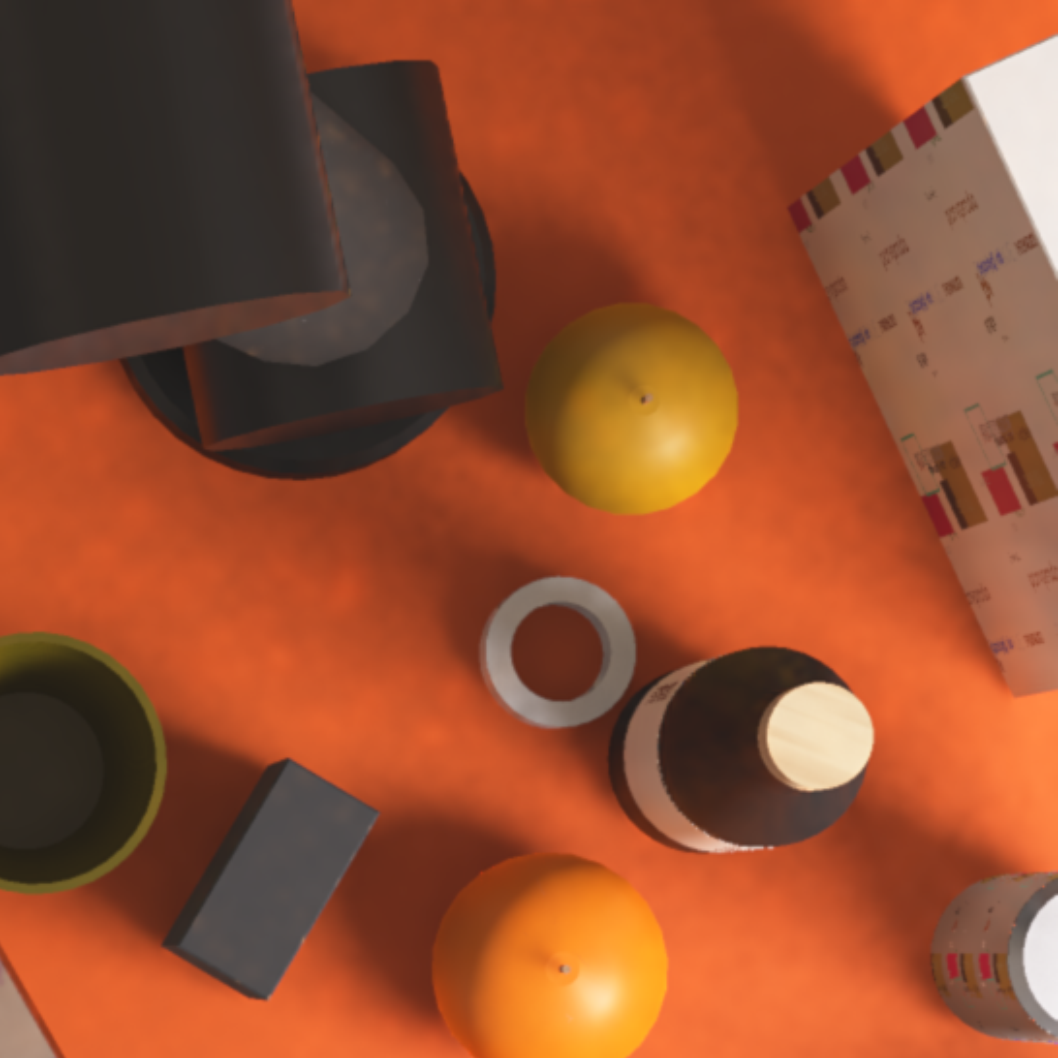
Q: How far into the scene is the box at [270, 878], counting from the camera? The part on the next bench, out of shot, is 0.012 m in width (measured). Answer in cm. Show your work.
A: True span ≈ 3.7 cm
Edge pixels: (220, 849), (323, 910)
Span in pixels = √((323 - 220)² + (910 - 849)²) = 120 px
Focal length ≈ 6140 px
Distance = focal length × true span / span in pixels = 6140 × 3.7 / 120 = 189.3 cm
